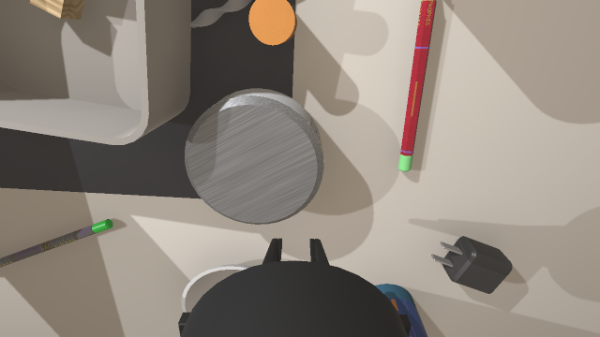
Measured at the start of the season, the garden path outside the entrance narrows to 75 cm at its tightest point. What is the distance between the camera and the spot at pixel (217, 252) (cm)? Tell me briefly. 25 cm or so.
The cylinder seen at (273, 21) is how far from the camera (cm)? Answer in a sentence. The camera is 15 cm from the cylinder seen at (273, 21).
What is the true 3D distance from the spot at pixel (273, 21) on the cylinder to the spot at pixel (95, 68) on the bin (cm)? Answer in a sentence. My estimate is 12 cm.
